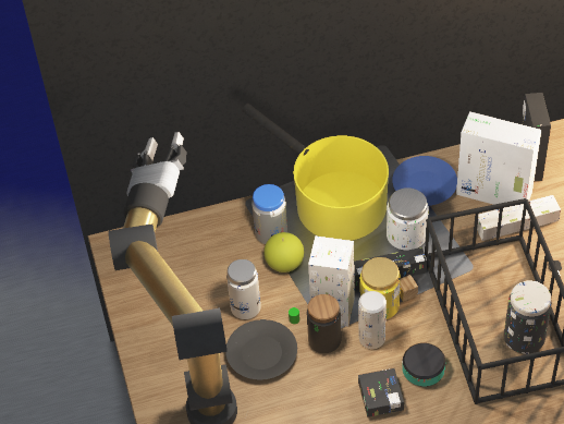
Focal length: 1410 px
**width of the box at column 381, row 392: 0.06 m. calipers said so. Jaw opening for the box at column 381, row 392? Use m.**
0.06 m

